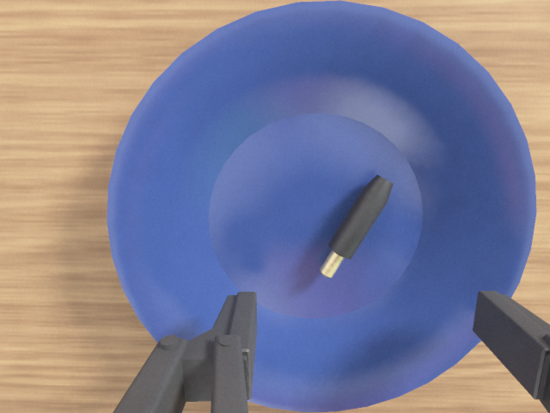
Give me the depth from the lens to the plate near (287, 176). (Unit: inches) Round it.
5 inches

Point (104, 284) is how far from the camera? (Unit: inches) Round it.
6 inches

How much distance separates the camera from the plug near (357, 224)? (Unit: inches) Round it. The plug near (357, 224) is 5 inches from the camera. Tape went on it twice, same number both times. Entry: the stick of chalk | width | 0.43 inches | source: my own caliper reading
5 inches

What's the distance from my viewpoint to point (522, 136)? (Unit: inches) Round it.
4 inches

